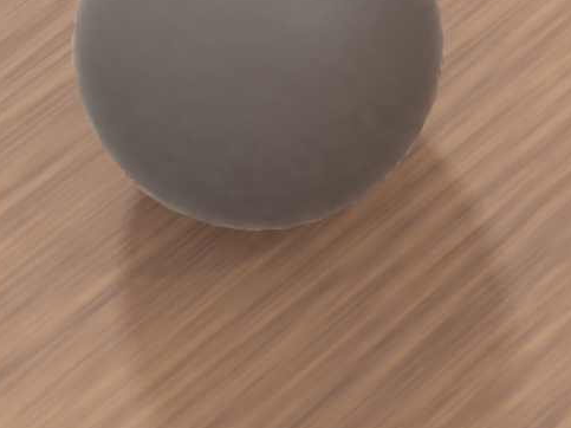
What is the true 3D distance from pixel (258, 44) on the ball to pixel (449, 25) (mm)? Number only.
83
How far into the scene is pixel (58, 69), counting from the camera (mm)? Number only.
381
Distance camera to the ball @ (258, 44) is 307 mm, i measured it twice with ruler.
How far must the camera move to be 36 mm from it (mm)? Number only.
271
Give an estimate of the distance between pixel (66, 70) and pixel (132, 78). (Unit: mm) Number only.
68
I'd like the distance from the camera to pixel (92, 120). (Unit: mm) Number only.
332
